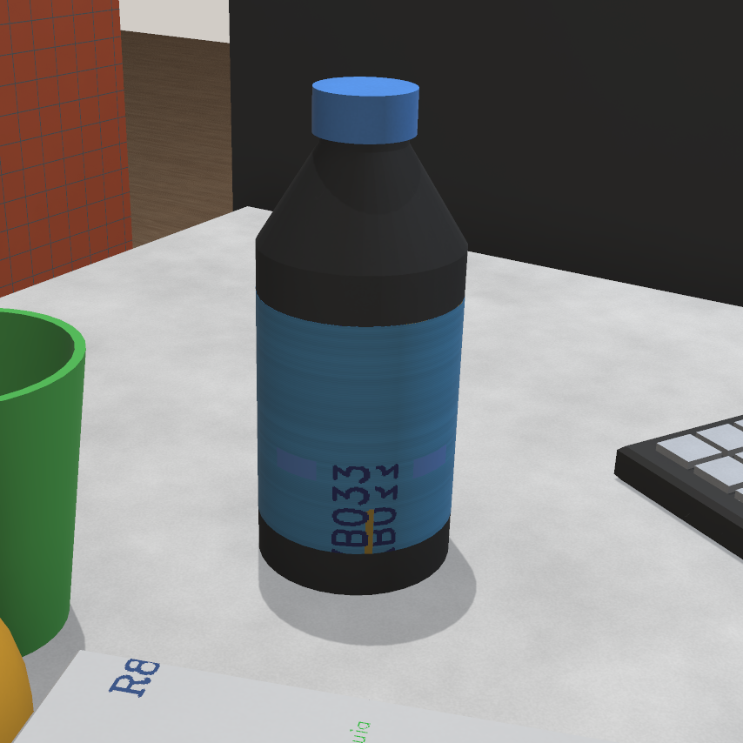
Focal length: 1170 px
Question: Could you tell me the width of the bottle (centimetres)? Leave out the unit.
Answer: 6.1

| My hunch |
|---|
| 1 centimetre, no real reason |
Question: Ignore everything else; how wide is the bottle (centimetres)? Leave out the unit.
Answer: 6.1

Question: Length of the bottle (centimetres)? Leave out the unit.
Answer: 15.4

